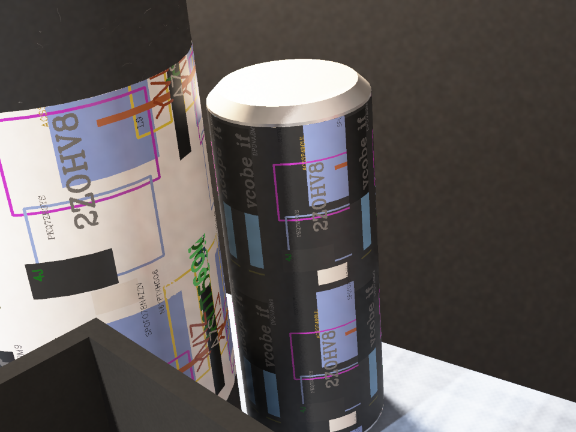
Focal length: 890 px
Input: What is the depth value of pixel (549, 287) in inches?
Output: 20.8 inches
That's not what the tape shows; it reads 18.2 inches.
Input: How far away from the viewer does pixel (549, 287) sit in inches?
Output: 18.2 inches
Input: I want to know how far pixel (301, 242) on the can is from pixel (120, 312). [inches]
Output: 2.2 inches
